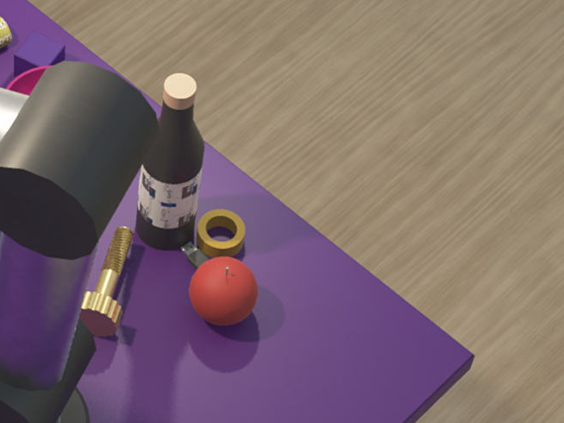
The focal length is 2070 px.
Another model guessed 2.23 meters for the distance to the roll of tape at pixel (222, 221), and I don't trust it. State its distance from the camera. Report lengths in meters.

2.11 meters.

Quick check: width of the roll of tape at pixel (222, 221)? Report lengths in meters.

0.05 meters.

